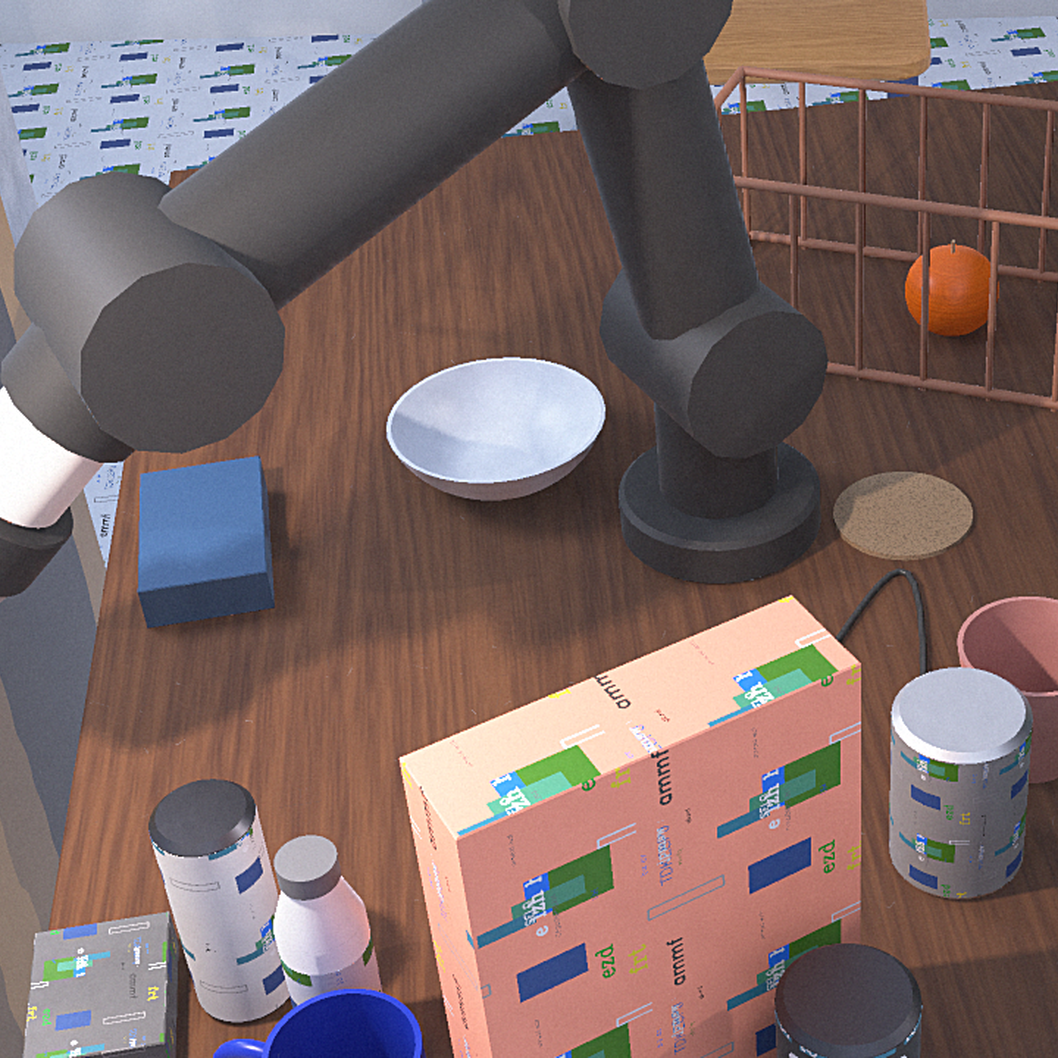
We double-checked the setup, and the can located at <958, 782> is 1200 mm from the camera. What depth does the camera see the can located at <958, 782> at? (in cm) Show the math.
Depth ≈ 120.0 cm (your figure)
There's nothing to calculate: the depth is 120.0 cm.
